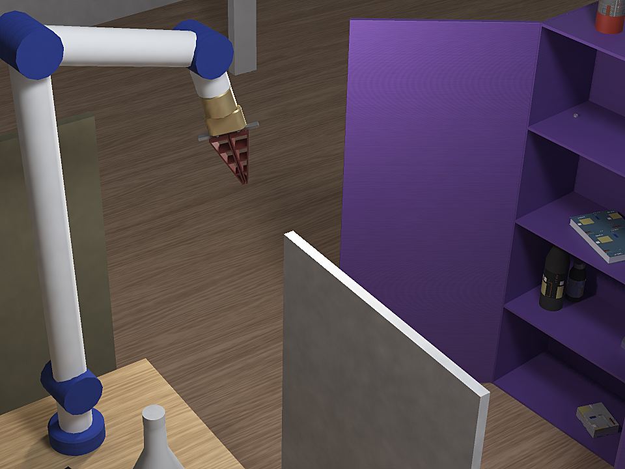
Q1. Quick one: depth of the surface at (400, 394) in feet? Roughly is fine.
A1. 7 feet

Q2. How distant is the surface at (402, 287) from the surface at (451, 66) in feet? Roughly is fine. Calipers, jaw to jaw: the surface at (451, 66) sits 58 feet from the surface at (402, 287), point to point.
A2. It looks closer to 2 feet, so I'd double-check that 58 feet.

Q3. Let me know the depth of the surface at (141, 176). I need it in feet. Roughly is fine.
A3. 13 feet

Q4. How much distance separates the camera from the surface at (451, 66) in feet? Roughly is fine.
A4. 9 feet

